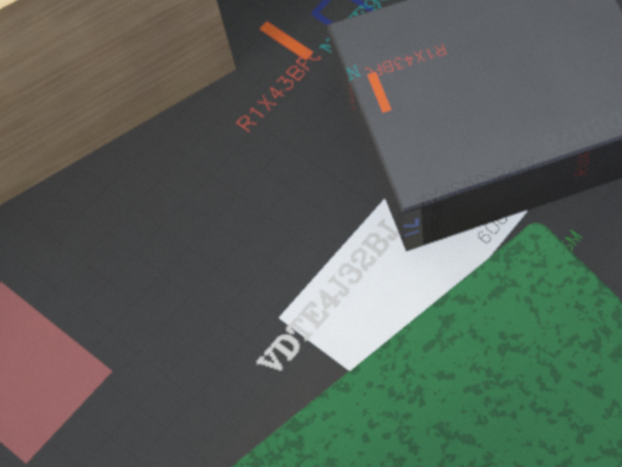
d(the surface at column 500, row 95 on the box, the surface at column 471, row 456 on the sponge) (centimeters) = 10.8
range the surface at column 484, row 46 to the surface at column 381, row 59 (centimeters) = 3.1
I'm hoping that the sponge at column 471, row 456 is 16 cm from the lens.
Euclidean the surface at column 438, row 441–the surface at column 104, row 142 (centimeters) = 15
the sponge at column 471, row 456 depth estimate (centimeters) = 33
